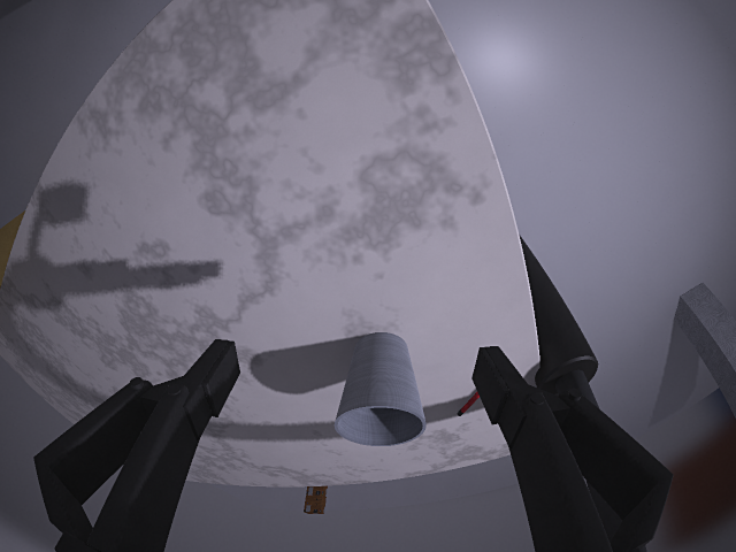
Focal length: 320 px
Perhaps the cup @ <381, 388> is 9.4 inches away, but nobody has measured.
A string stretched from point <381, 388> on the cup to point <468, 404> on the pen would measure 7.9 inches.
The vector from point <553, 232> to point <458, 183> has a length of 51.1 inches.
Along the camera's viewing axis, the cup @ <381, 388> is 10 inches out.
